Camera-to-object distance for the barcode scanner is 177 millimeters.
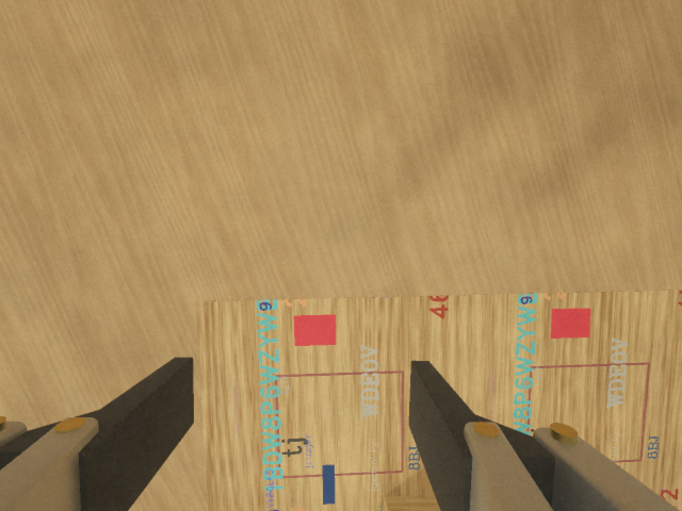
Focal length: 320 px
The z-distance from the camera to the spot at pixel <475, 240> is 183 millimeters.
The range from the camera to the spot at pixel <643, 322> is 192 millimeters.
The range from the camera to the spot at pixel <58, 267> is 174 millimeters.
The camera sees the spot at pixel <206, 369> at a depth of 183 millimeters.
